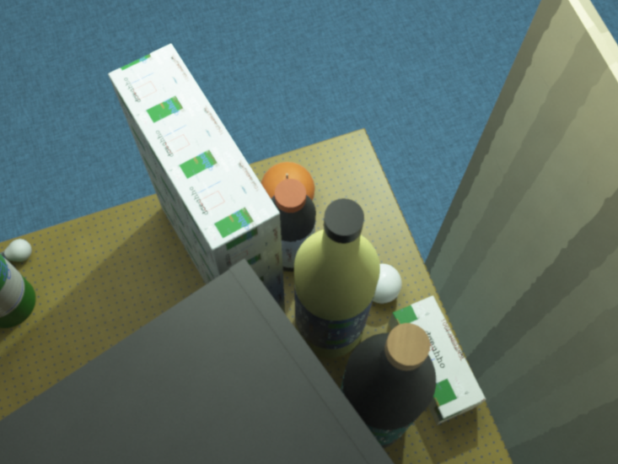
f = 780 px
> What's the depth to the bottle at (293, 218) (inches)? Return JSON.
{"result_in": 30}
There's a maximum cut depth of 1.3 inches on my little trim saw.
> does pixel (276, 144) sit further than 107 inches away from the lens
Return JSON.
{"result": false}
